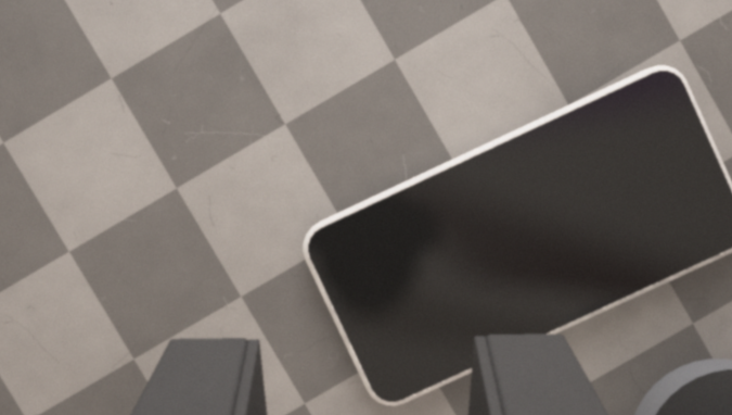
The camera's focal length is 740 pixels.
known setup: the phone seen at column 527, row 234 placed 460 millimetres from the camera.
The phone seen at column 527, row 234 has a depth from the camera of 460 millimetres.
